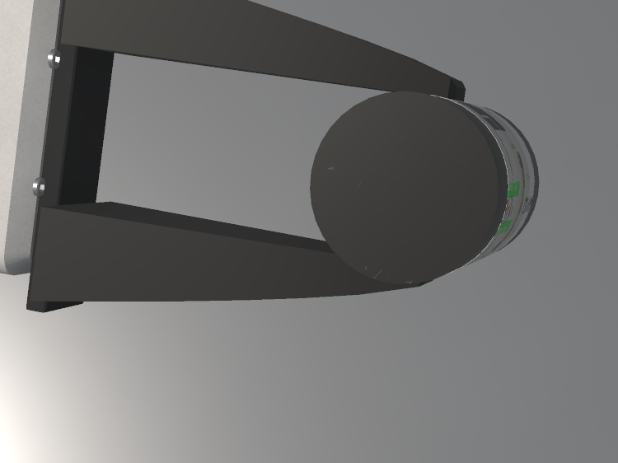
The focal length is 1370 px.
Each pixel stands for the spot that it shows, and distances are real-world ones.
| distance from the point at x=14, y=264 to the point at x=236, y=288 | 6.3 cm |
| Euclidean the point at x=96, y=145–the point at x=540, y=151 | 21.4 cm |
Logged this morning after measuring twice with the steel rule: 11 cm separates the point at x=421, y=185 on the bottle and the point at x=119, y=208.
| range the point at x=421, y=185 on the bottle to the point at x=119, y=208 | 11 cm |
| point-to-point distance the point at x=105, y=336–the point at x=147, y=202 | 5.4 cm |
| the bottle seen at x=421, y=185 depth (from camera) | 28.8 cm |
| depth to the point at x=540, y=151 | 52 cm |
